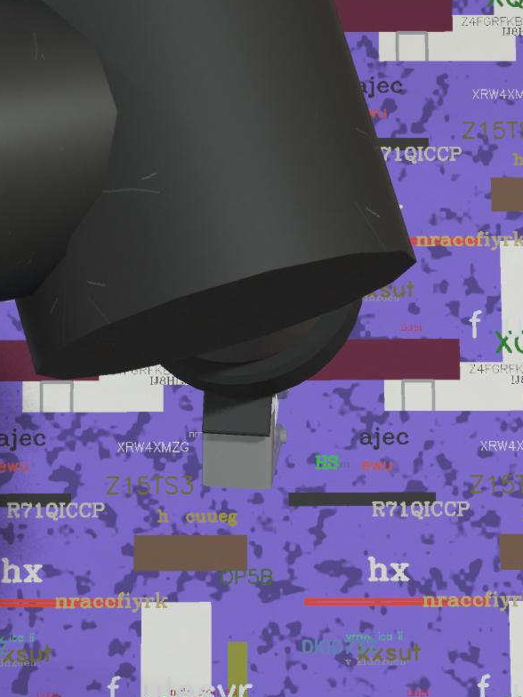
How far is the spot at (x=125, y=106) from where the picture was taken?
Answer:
I'd say 0.354 meters.
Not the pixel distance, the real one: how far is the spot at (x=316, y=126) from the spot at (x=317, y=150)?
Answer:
Approximately 0.005 meters.
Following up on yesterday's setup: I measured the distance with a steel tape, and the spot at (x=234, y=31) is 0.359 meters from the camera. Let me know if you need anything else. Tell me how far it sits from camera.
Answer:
Depth: 0.359 meters.
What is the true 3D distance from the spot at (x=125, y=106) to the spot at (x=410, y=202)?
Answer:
I get 0.615 meters.
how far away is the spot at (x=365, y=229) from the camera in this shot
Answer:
The depth is 0.363 meters.
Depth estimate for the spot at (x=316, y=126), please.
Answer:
It's 0.362 meters away.
